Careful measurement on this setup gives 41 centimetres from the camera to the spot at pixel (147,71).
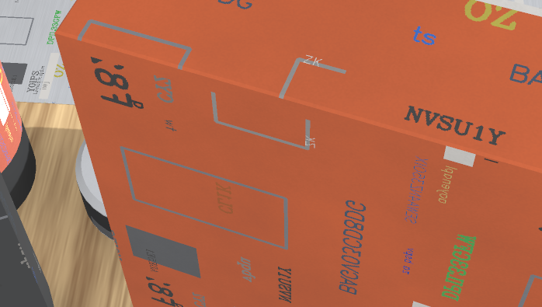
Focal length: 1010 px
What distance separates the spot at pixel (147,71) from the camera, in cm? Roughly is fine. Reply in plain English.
The camera is 41 centimetres from the spot at pixel (147,71).
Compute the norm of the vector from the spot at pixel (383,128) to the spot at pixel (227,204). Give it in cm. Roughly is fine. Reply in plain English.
It comes to 11 centimetres.
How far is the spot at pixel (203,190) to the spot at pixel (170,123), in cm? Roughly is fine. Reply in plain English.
It comes to 5 centimetres.
